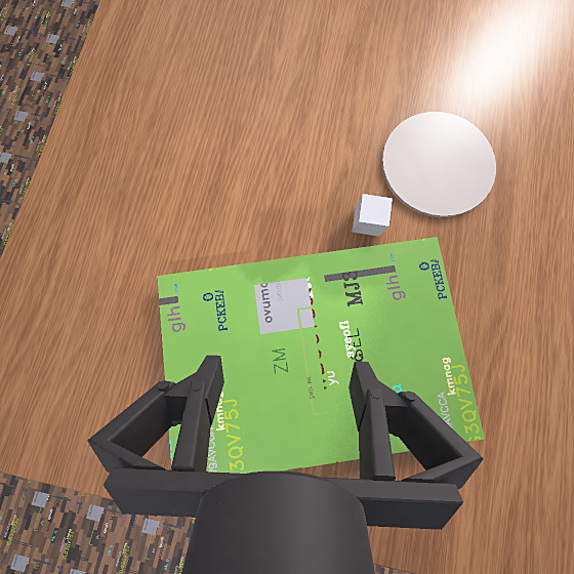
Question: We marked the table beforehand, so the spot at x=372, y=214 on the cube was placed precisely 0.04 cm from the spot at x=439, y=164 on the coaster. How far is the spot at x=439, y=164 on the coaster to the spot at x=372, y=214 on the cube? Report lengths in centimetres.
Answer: About 8.9 cm, going by the photo. Is 0.04 cm a typo?

